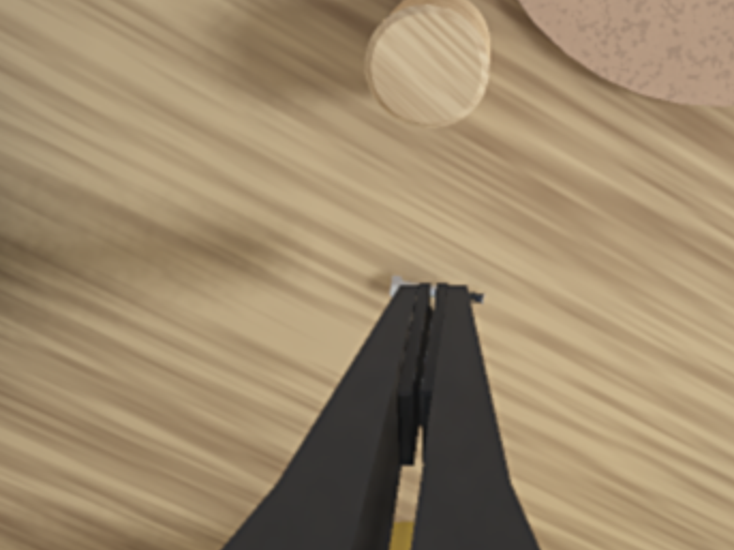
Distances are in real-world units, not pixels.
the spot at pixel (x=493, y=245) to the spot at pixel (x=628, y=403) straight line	5.4 centimeters
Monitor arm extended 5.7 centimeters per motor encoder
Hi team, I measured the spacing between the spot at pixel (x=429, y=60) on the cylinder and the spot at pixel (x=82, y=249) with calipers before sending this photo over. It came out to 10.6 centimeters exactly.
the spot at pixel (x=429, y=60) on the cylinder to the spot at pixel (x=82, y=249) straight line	10.6 centimeters
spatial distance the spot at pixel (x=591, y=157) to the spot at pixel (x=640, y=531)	11.1 centimeters
